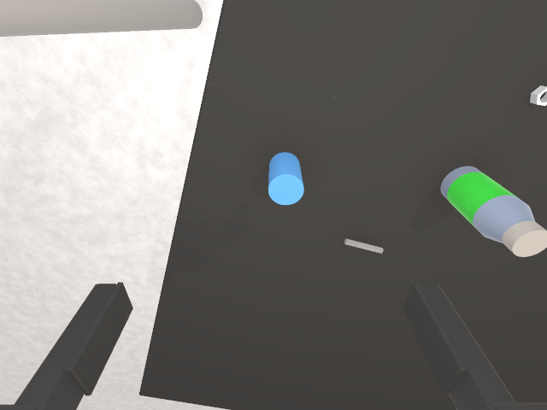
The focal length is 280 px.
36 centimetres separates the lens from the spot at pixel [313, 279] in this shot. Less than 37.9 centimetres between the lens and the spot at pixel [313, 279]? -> Yes.
